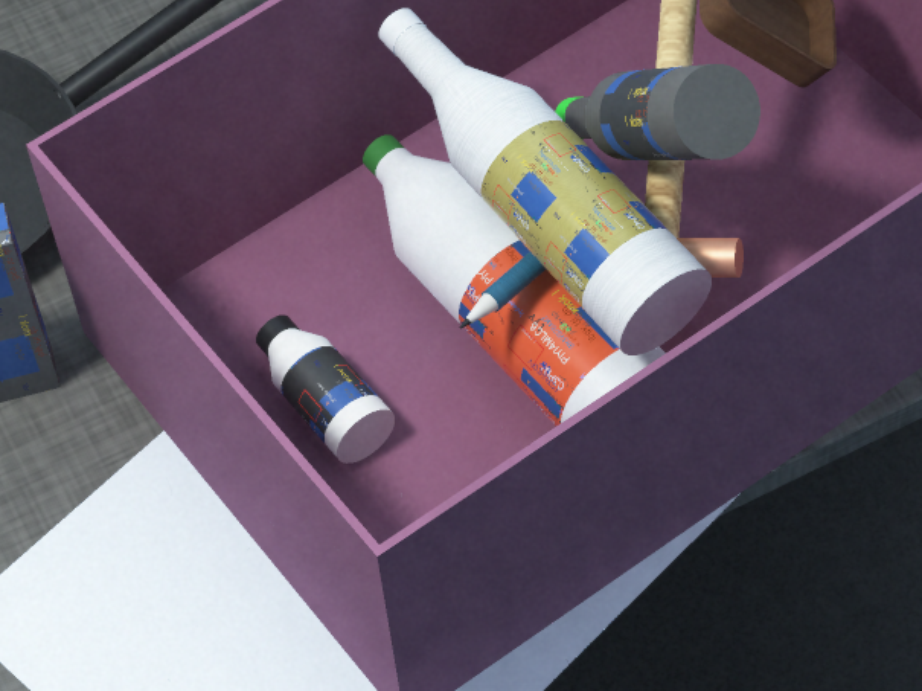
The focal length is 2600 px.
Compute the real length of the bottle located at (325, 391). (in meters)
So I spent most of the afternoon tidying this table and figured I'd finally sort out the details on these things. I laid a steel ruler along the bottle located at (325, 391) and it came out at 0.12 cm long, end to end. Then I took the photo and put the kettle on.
That 0.12 cm doesn't fit this picture. I'd estimate 0.12 m.
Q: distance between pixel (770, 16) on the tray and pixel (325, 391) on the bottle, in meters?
That's roughly 0.41 m.
